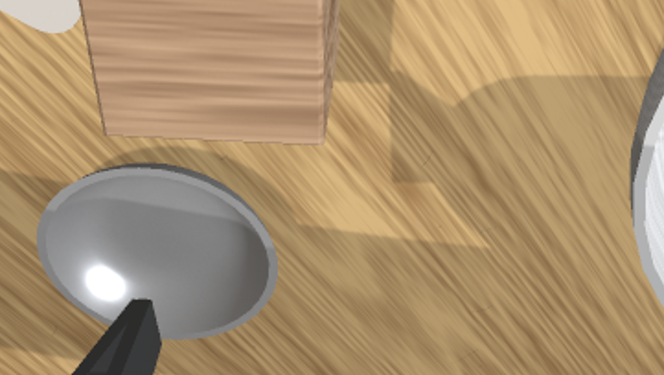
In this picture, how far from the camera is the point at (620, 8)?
Approximately 0.24 metres
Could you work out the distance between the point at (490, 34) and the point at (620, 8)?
Approximately 0.039 metres
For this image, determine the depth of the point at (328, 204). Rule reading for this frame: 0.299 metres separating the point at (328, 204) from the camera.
0.299 metres
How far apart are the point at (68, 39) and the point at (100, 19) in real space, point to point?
Approximately 0.075 metres
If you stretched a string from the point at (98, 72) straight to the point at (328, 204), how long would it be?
Approximately 0.114 metres
